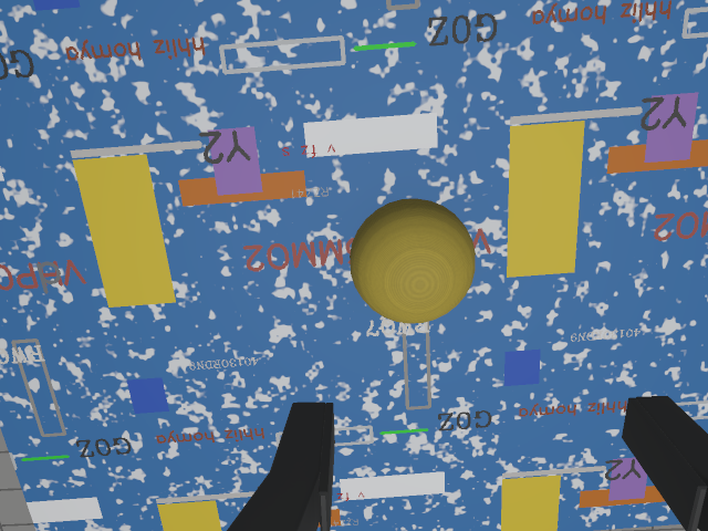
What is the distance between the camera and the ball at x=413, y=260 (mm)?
175
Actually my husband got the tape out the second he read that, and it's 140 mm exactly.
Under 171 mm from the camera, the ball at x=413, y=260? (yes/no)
Yes.
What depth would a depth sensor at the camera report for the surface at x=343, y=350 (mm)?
186
